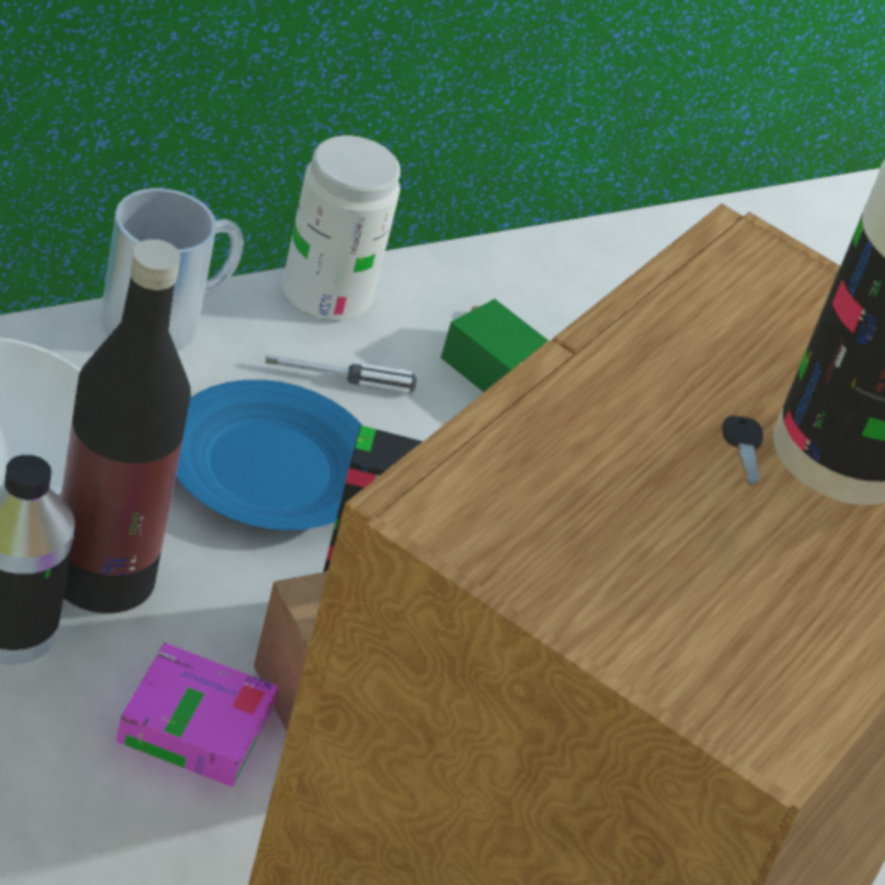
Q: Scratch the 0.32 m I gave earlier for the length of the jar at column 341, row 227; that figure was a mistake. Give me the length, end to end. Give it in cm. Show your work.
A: Depth ≈ 201.6 cm
Endpoints: (322, 317), (362, 138)
Size in pixels = √((362 - 322)² + (317 - 138)²) = 183 px
Focal length ≈ 2480 px
Physical size = depth · size in pixels / focal length = 201.6 · 183 / 2480 = 14.9 cm
